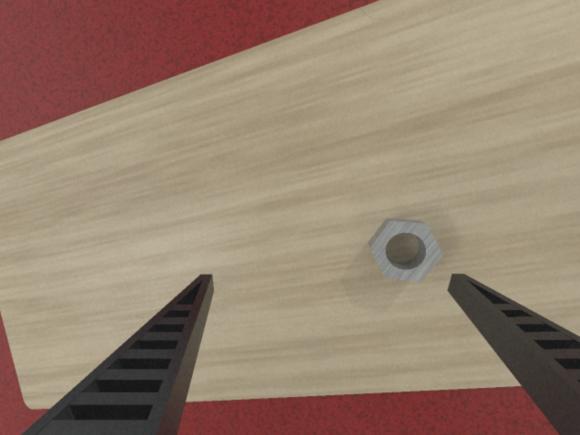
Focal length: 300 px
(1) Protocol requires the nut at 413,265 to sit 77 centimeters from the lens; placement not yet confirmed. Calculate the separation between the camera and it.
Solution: Its depth is about 17.4 centimeters.
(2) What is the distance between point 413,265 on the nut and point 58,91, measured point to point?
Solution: Looks like 28.2 centimeters.
